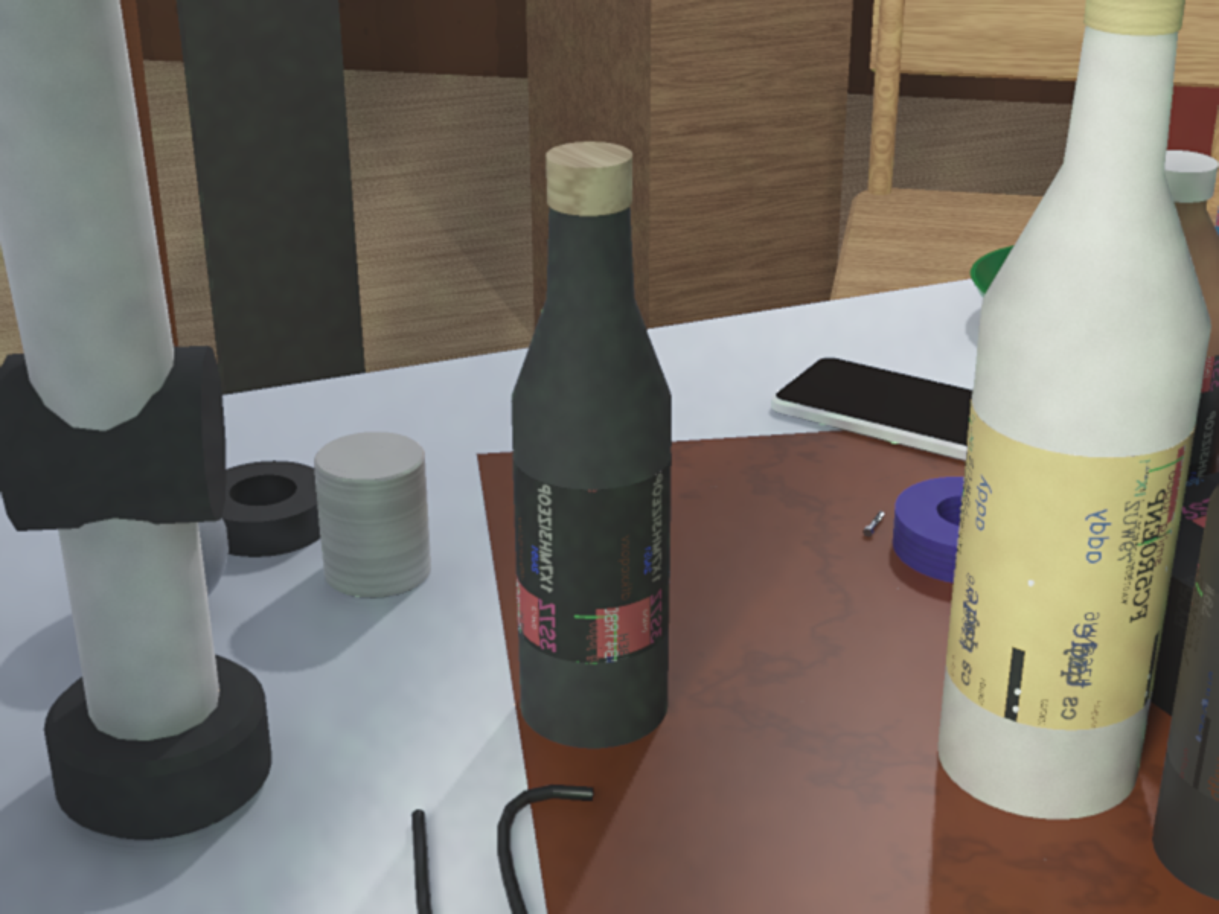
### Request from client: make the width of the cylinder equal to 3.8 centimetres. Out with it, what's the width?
4.8 centimetres

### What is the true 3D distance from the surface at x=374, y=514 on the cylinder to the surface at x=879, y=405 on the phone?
31 centimetres

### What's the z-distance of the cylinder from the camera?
77.3 centimetres

